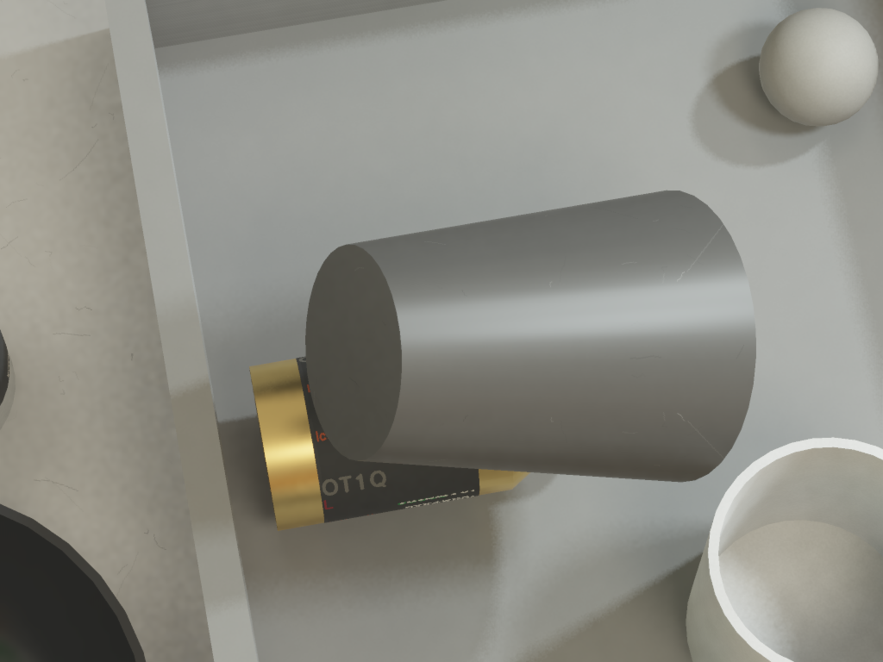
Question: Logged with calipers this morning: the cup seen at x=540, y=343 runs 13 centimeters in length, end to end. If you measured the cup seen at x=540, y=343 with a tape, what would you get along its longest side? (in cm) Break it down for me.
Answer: Physical size ≈ 13.0 cm (from the question)
No estimate is needed, so the answer is 13.0 cm.
